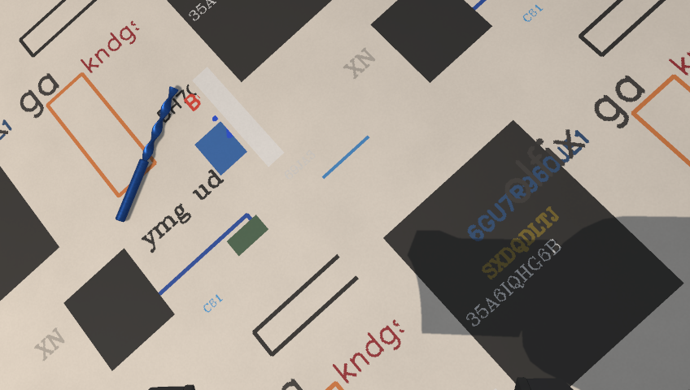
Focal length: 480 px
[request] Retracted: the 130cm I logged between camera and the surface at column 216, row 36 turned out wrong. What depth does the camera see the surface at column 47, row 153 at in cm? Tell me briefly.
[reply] Roughly 19.3 cm.
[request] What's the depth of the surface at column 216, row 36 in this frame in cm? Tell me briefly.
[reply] Maybe 19.1 cm.
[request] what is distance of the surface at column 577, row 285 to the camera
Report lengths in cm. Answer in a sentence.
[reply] The surface at column 577, row 285 sits about 16.1 cm away.
